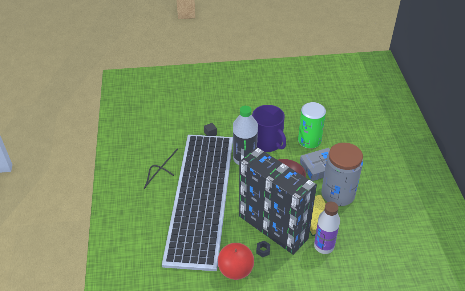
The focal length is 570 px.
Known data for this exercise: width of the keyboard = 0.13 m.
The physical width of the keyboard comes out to 0.13 m.
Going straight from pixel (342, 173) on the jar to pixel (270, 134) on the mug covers 0.26 m.
